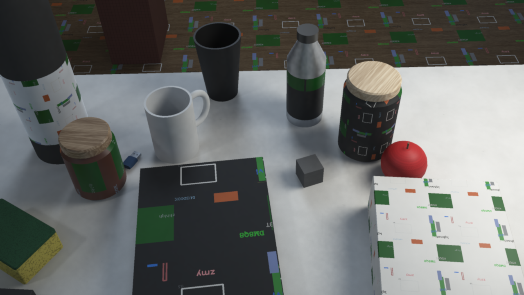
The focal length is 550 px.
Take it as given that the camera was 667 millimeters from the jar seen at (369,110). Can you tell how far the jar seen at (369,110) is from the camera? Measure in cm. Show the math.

Depth = 66.7 cm (given)
Answer: 66.7 cm
